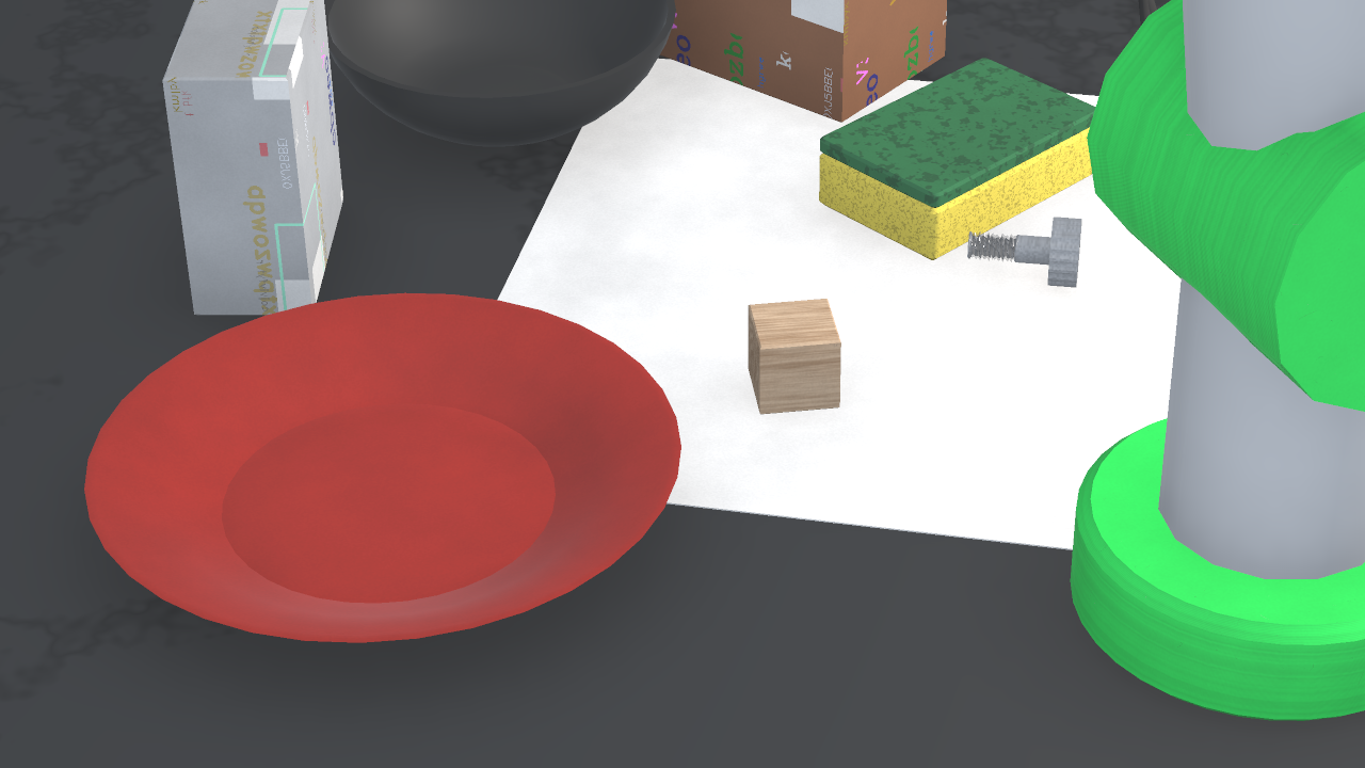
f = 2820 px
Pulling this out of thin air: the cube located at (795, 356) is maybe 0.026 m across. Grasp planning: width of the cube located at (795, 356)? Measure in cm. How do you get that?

Depth ≈ 91.6 cm
Edges: (749, 359), (840, 352)
Apparent size = sqrt((840 - 749)^2 + (359 - 352)^2) = 91 px
Actual size = depth * apparent size / focal length = 91.6 * 91 / 2820 = 3.0 cm
